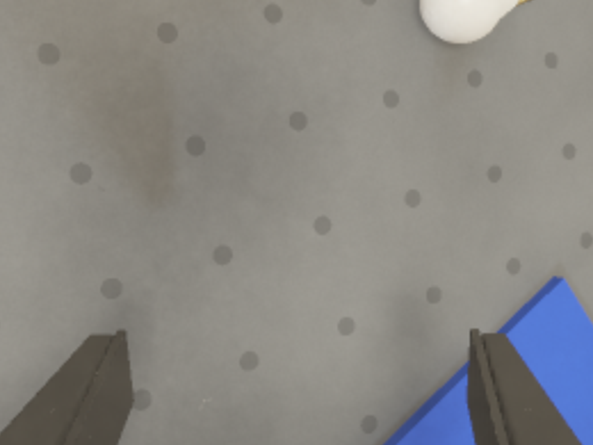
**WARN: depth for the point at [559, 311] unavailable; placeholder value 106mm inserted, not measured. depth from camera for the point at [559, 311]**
254mm

